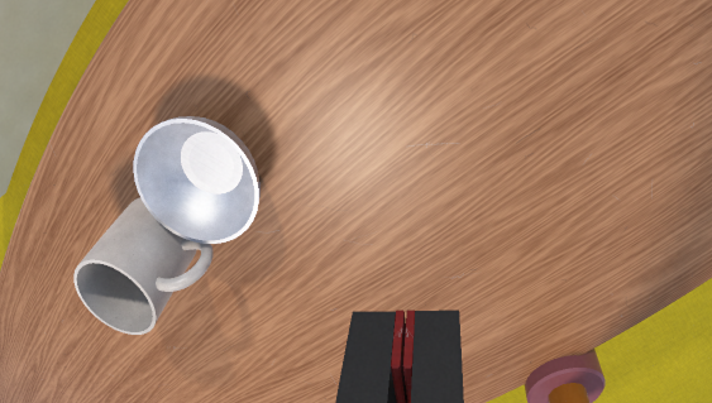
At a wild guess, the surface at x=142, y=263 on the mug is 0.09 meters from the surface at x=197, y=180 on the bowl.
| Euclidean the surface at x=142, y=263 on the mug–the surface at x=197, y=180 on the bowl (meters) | 0.08 |
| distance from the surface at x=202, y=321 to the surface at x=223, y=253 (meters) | 0.1 |
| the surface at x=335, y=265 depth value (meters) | 0.4 |
